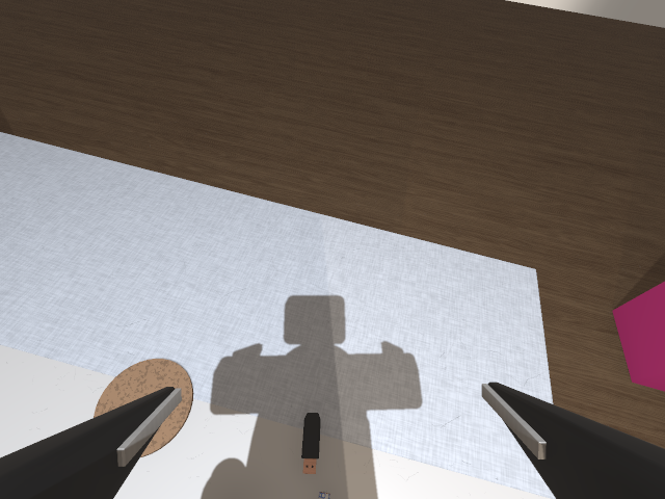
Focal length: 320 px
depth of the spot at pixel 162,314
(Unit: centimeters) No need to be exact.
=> around 39 centimetres
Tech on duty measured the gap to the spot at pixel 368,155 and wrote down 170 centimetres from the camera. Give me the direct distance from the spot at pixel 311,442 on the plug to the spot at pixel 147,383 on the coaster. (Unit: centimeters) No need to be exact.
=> around 19 centimetres
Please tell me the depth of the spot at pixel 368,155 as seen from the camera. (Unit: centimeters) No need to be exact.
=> 170 centimetres
